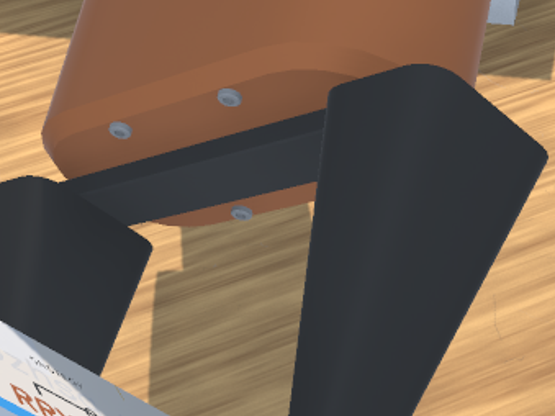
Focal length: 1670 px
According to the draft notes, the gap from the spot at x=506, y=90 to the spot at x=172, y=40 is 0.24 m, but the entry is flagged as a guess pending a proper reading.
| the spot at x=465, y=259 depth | 0.31 m |
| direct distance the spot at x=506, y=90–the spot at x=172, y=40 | 0.526 m |
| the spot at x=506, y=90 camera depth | 0.859 m |
